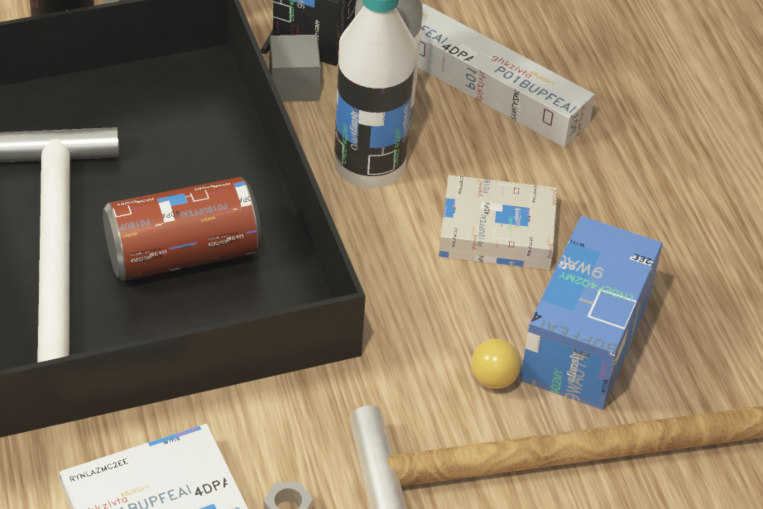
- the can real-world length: 0.13 m
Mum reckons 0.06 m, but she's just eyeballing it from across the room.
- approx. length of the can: 0.13 m
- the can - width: 0.07 m
